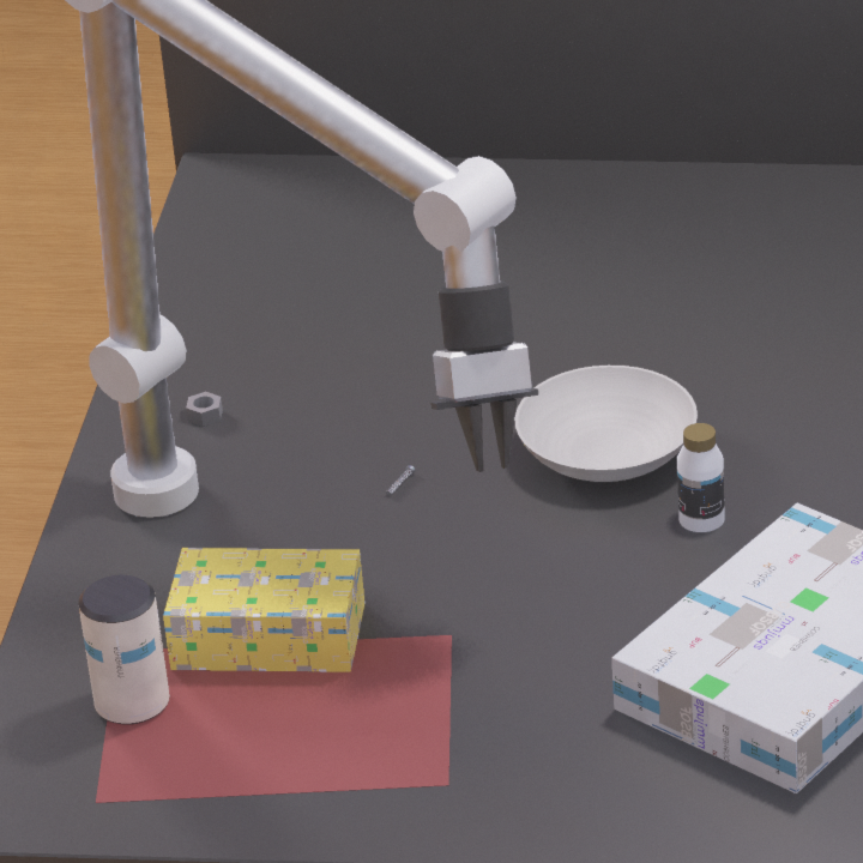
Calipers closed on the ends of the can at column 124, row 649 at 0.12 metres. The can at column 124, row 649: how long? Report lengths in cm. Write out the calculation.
Actual size ≈ 12.0 cm, as given
No estimate is needed, so the answer is 12.0 cm.
